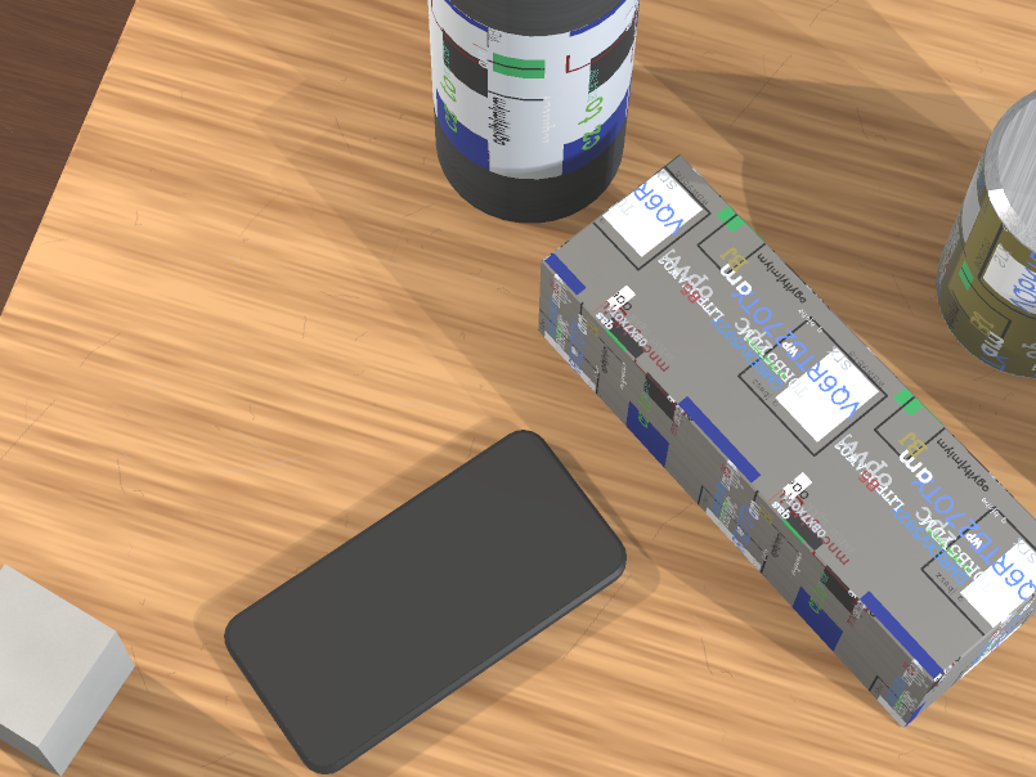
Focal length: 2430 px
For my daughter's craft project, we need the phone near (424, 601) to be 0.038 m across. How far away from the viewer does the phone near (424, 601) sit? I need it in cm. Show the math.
True size ≈ 6.9 cm
Endpoints: (374, 523), (478, 675)
Size in pixels = √((478 - 374)² + (675 - 523)²) = 184 px
Distance = focal length × true size / size in pixels = 2430 × 6.9 / 184 = 91.1 cm
